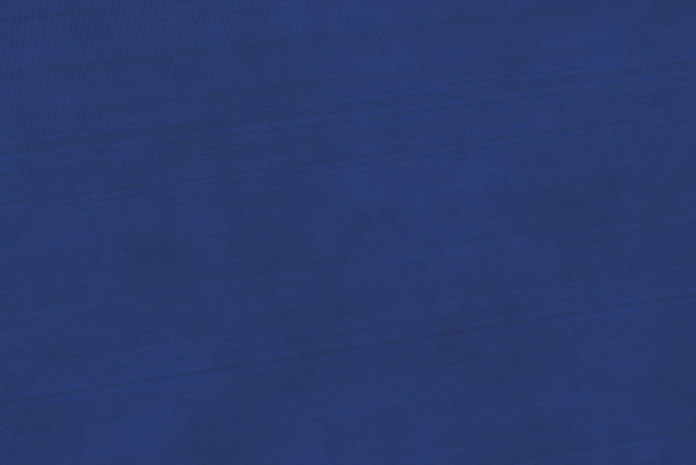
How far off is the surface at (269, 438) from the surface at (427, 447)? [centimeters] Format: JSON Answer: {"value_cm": 8}
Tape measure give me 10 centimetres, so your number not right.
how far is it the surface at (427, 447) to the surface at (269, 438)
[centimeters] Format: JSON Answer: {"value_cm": 10}
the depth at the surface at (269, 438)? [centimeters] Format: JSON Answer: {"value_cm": 158}
